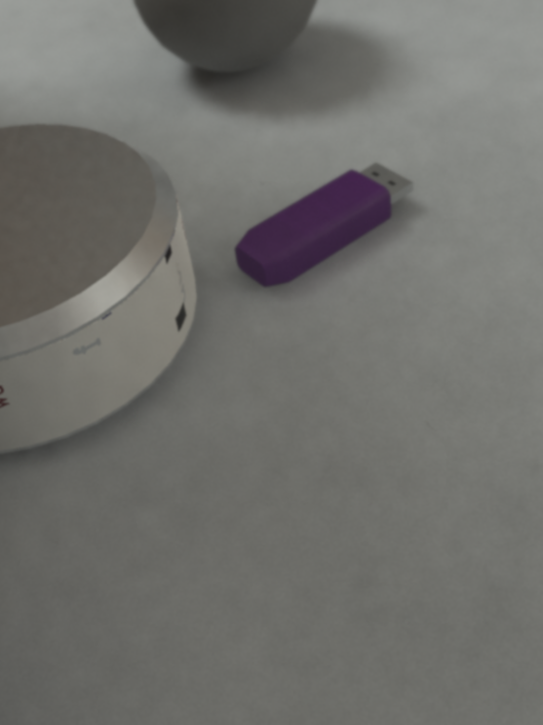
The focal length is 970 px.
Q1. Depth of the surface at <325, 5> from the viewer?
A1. about 34.7 cm

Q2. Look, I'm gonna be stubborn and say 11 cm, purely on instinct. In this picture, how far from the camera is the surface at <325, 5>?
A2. about 34.7 cm

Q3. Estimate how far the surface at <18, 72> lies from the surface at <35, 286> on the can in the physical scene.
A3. about 17 cm

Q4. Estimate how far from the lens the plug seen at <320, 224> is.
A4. about 24 cm

